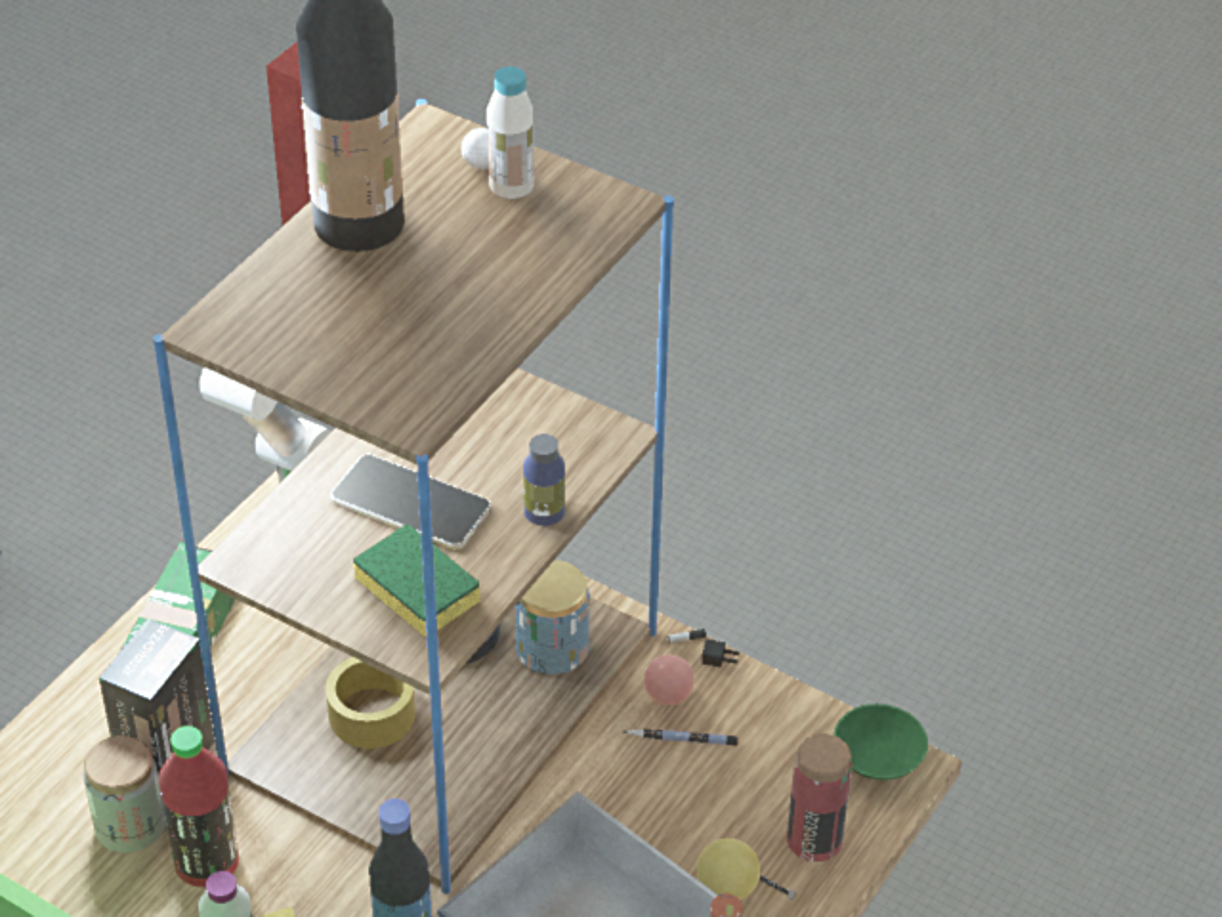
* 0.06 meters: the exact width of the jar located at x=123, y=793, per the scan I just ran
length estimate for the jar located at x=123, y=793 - 0.1 meters
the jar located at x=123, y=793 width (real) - 0.06 meters
